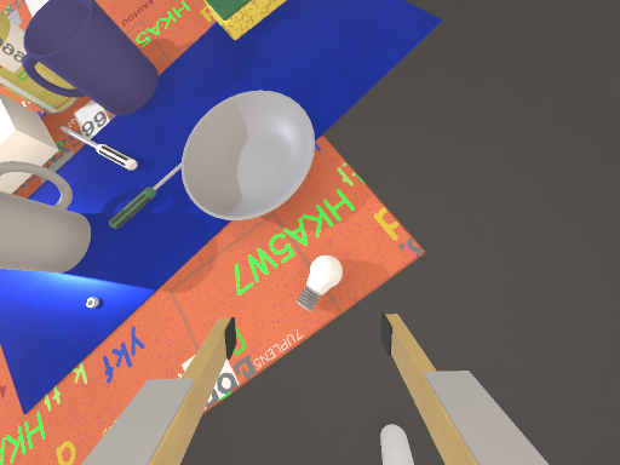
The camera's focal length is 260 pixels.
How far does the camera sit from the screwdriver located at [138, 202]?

Approximately 29.1 cm

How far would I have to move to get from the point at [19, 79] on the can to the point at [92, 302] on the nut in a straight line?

Approximately 29.5 cm

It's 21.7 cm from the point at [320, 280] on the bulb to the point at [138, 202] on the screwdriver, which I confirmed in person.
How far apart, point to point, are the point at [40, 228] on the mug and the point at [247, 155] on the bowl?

Approximately 20.9 cm

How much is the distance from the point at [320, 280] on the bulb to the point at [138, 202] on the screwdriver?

21.7 cm

